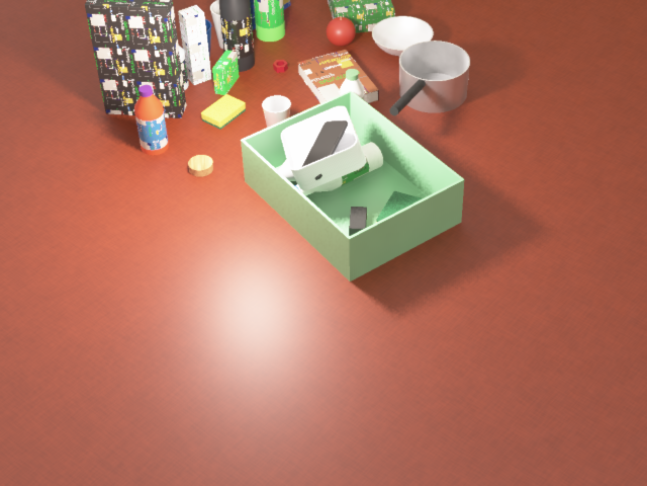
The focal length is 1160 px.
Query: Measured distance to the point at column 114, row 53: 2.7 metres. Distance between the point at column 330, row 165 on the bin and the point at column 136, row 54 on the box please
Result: I get 0.58 metres.
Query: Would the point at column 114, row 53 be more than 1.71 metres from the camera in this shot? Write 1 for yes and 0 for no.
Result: 1
